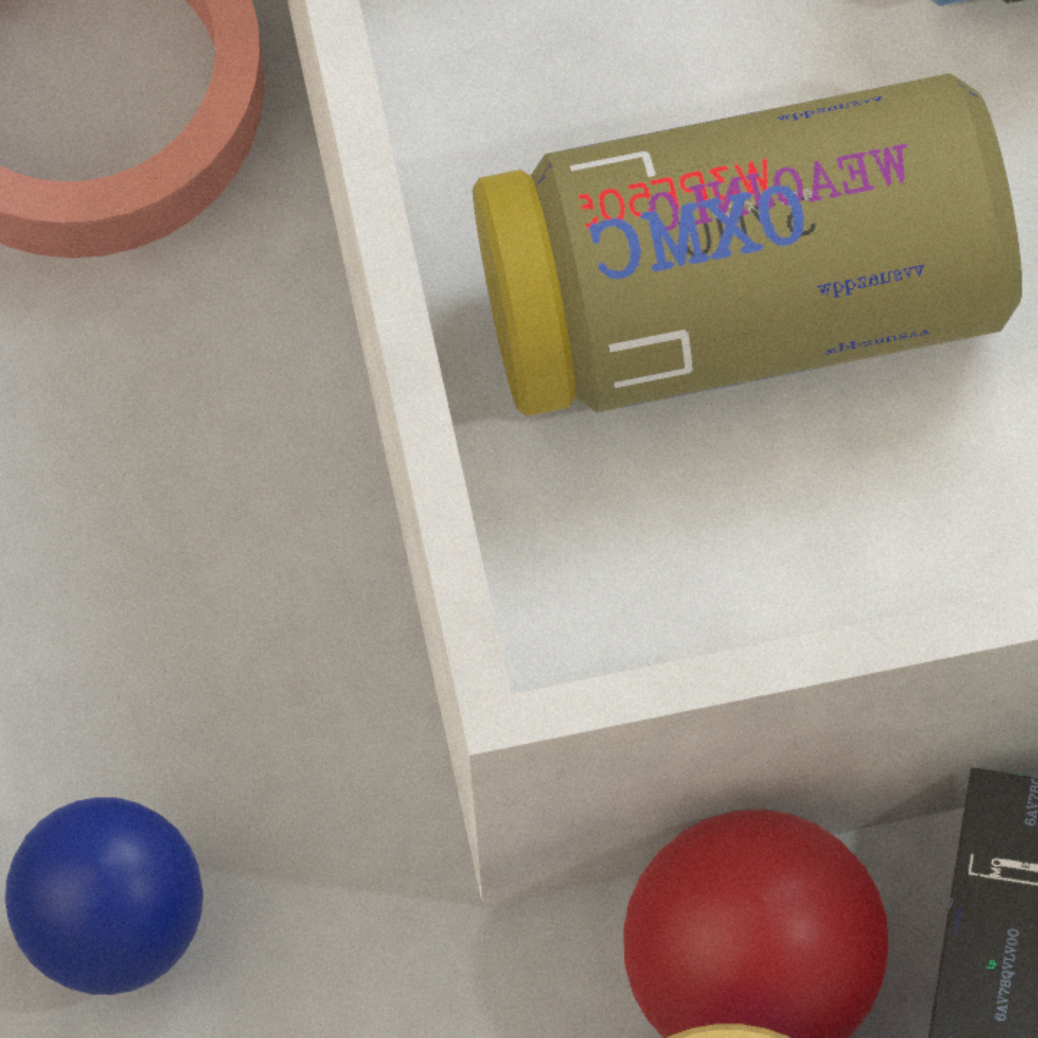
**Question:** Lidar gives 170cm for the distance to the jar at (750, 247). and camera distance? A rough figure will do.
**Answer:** 170cm

